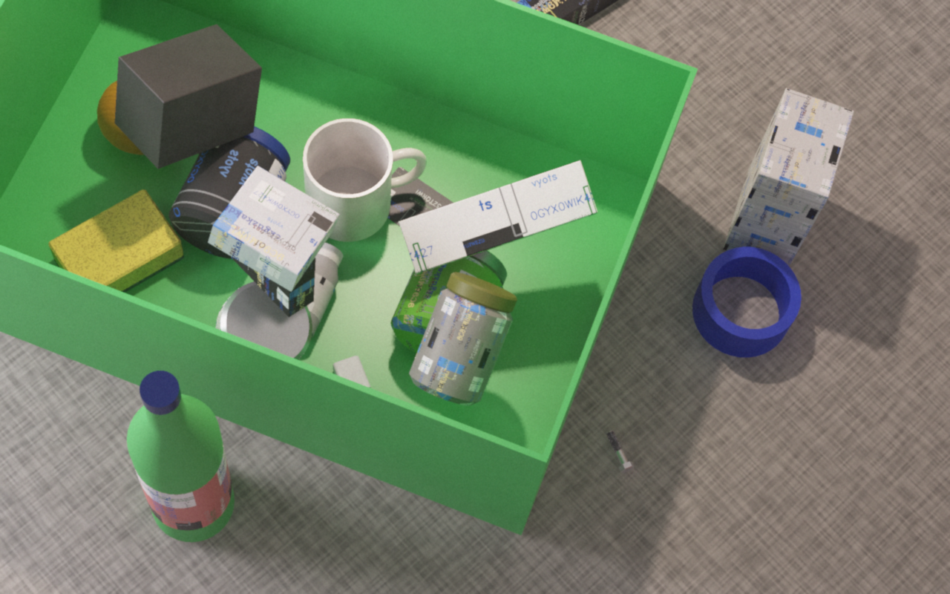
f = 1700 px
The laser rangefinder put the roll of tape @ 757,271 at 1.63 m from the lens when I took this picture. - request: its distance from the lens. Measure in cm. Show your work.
Distance ≈ 163.0 cm (from the question)
No estimate is needed, so the answer is 163.0 cm.
